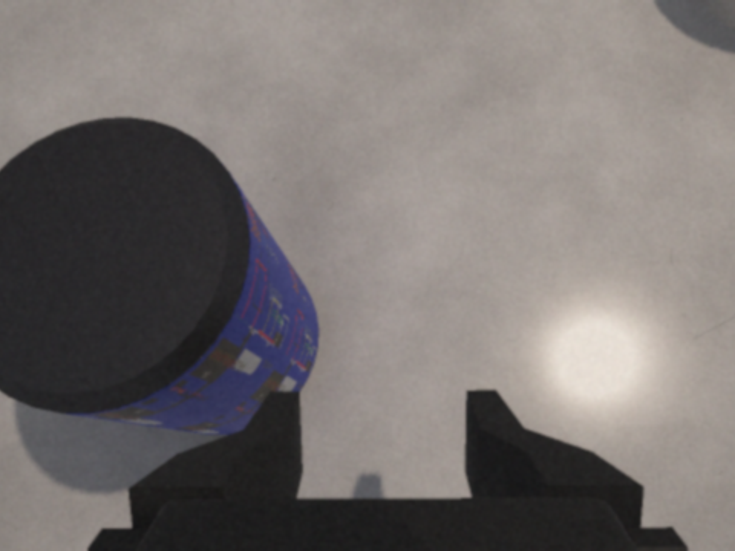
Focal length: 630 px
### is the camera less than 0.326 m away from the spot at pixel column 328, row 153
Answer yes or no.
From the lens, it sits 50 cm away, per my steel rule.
No

